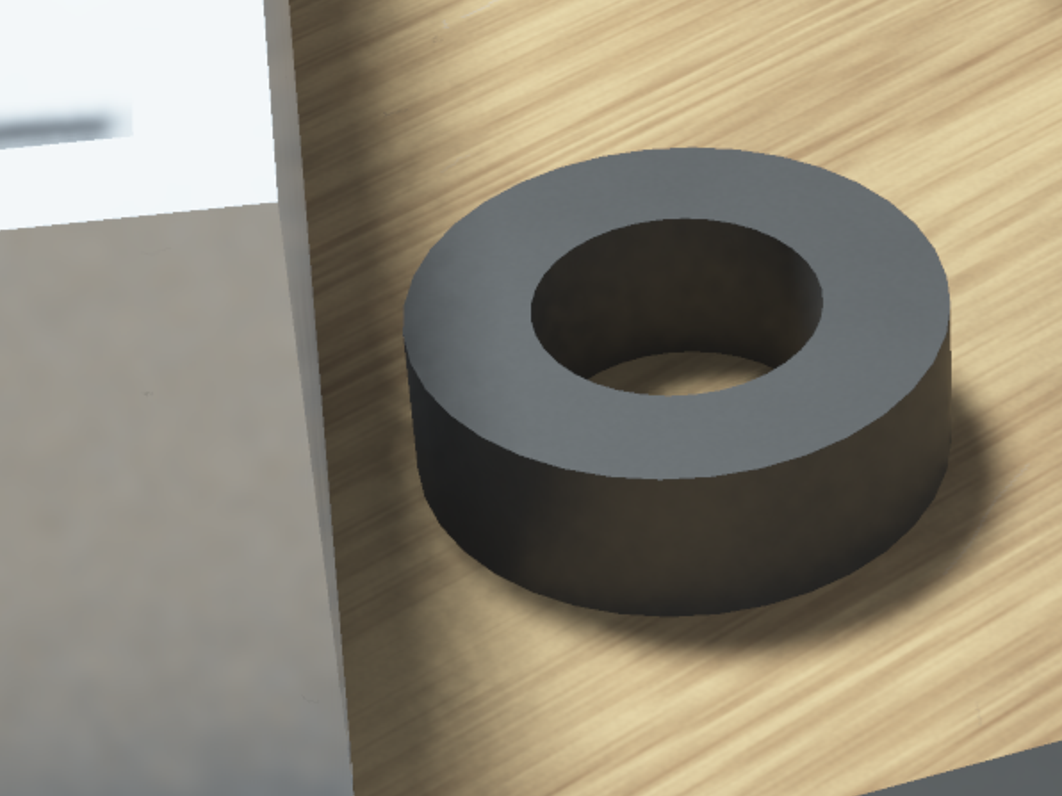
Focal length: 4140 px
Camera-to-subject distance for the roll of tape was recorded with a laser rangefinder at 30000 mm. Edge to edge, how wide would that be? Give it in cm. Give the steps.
30000 mm can't be right, so I'll go by the picture.
Depth ≈ 44.3 cm
Edges: (408, 382), (950, 382)
Apparent span = 950 - 408 = 542 px
Physical span = depth × apparent span / focal length = 44.3 × 542 / 4140 = 5.8 cm
